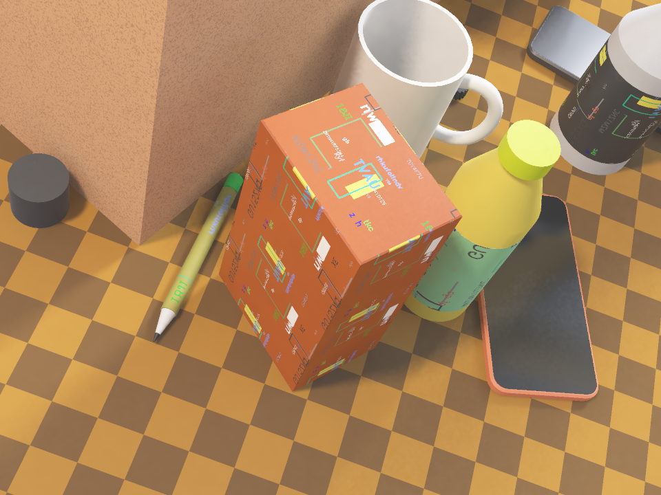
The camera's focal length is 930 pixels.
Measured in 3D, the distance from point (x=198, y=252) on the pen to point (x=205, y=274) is 0.015 m.
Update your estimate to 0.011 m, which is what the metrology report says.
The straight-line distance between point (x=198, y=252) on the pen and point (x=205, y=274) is 0.011 m.
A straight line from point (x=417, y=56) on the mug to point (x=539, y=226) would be 0.106 m long.
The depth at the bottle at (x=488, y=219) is 0.365 m.
